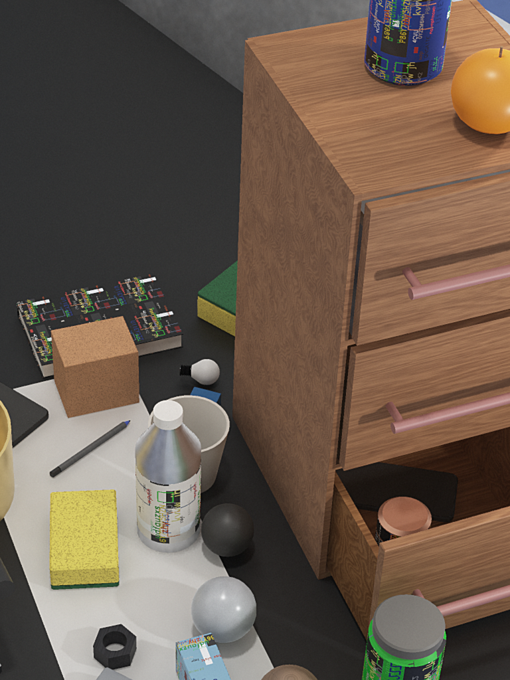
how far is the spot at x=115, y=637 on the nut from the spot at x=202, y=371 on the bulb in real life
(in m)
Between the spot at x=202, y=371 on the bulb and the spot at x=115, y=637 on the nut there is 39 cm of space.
0.39 metres
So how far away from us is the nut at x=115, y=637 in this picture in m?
roughly 1.62 metres
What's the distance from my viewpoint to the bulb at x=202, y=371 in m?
roughly 1.9 metres
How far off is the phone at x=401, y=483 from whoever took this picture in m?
roughly 1.78 metres
